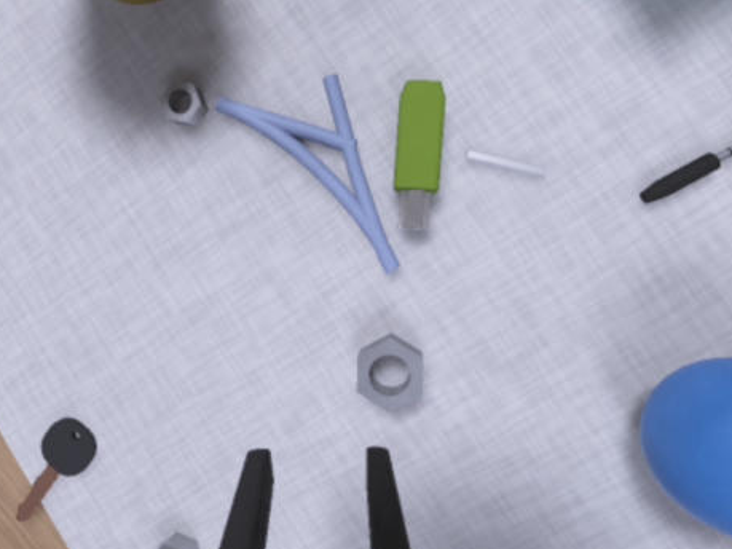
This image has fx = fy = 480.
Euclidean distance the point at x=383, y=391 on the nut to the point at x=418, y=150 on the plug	9.6 cm
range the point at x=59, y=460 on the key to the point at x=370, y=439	14.6 cm
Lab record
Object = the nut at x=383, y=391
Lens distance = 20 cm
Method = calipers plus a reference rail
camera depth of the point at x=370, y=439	21.1 cm
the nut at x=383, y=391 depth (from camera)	20 cm
